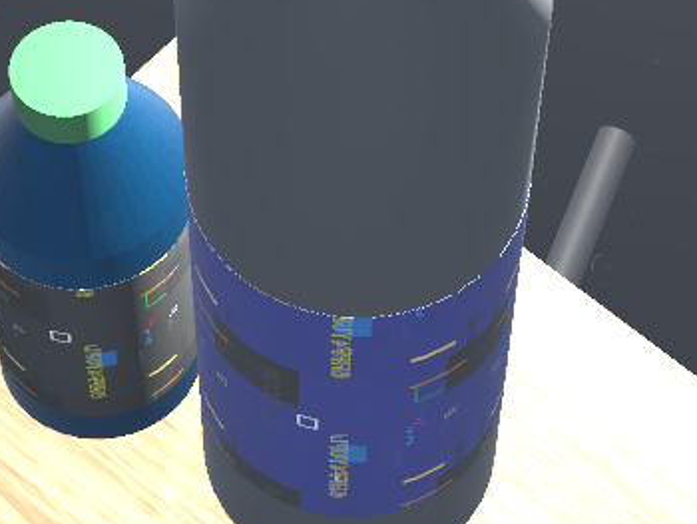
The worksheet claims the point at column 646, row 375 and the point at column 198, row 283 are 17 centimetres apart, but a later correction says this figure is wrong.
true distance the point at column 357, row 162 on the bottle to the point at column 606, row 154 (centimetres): 99
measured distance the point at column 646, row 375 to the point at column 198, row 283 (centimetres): 18.2
